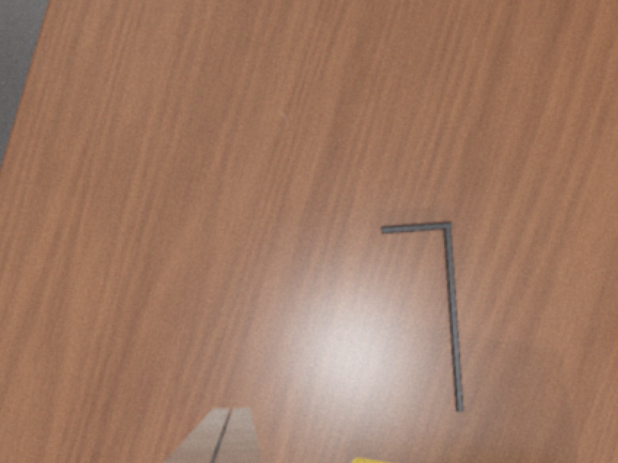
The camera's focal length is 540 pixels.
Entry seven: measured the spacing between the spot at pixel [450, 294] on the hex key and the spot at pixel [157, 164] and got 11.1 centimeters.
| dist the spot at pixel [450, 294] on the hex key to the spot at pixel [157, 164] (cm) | 11.1 |
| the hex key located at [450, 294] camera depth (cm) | 18.5 |
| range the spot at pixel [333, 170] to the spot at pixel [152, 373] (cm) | 9.6 |
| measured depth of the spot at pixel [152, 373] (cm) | 19.2 |
